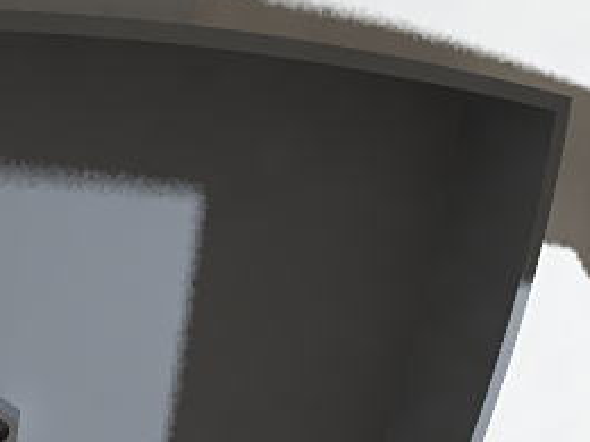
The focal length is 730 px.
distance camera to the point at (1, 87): 203 millimeters.
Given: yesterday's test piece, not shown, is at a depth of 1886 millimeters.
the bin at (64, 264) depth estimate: 223 millimeters.
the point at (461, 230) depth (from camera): 242 millimeters.
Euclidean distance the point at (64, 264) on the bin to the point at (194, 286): 43 millimeters.
